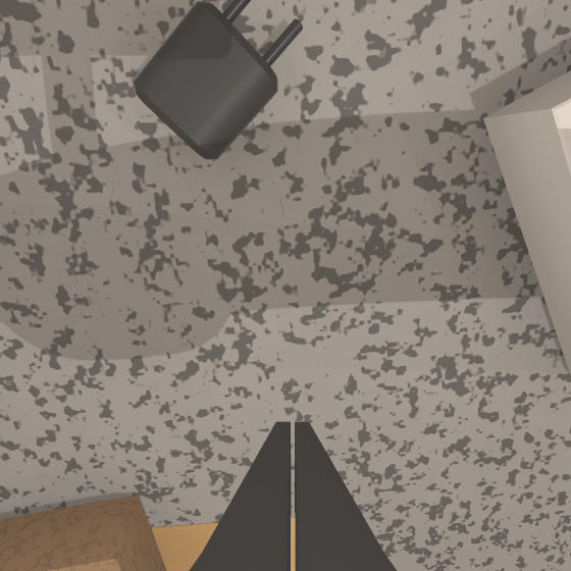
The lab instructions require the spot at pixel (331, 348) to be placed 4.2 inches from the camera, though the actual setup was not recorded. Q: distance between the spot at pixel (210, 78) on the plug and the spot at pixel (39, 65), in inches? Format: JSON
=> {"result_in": 2.9}
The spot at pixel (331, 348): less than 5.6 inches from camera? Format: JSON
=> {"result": false}
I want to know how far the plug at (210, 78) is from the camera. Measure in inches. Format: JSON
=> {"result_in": 5.3}
